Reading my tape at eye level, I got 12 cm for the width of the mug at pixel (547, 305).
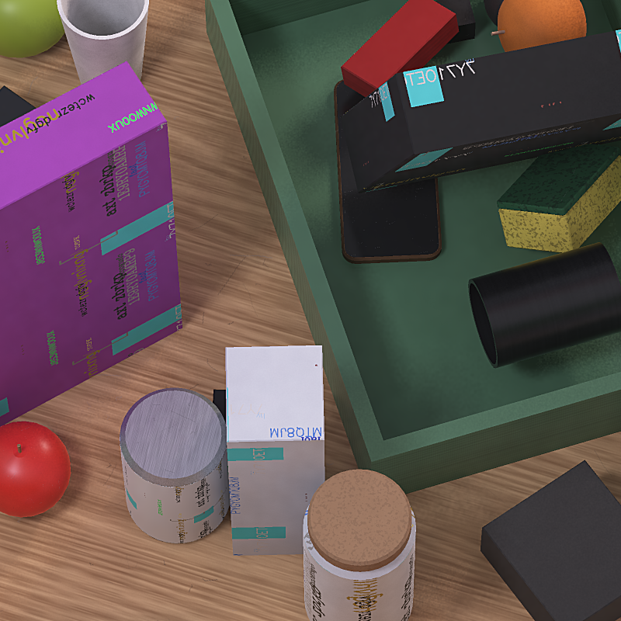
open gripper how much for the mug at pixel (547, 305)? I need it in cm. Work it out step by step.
Actual span ≈ 12.0 cm, as given
So the width is 12.0 cm.
